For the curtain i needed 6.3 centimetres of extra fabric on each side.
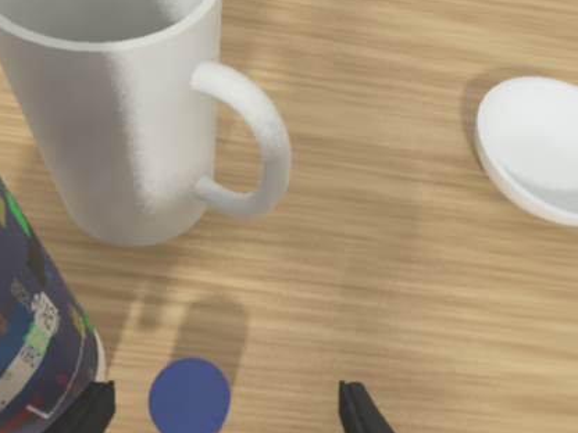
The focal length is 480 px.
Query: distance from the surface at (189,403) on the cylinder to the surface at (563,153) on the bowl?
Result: 24.3 centimetres.
